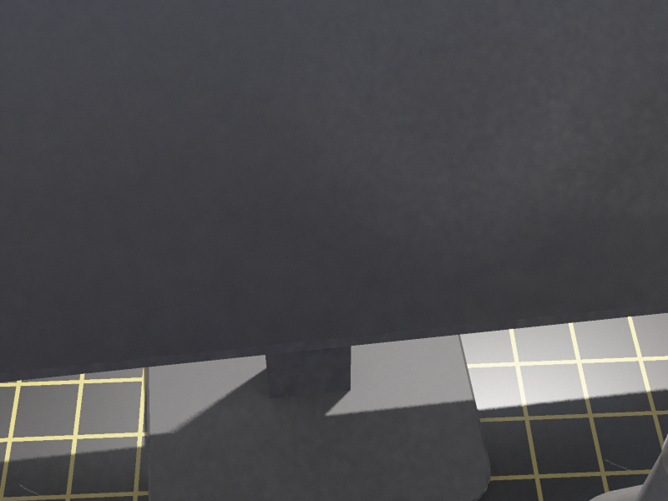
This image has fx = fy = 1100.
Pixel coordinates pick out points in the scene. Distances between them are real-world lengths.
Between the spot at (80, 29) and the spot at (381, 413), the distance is 0.361 metres.
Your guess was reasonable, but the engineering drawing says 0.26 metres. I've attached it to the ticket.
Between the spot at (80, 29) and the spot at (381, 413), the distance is 0.26 metres.
